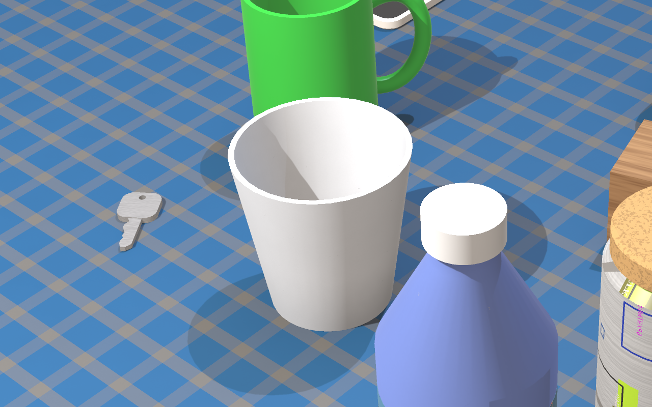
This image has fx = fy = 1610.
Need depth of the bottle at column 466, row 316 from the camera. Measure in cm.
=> 56.3
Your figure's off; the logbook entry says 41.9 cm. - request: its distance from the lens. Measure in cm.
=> 41.9
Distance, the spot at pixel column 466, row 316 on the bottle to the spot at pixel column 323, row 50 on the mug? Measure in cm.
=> 25.3
